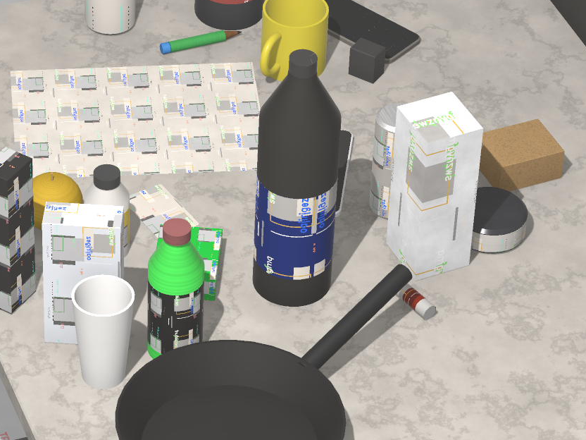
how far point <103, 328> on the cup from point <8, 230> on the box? 0.5 ft
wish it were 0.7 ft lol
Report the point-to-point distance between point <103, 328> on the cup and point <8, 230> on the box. 0.5 ft
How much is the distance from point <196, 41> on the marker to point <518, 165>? 1.5 ft
